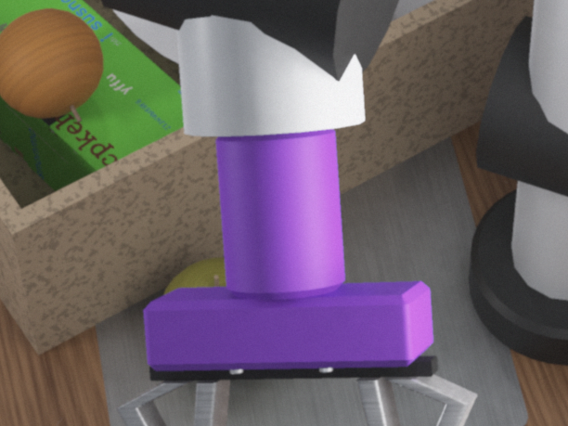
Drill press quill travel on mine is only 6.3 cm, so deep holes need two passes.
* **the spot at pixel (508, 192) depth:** 134.3 cm
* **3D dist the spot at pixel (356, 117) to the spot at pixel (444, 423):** 11.5 cm
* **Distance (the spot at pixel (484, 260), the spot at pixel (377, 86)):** 11.7 cm
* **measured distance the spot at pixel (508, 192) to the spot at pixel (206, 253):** 18.7 cm
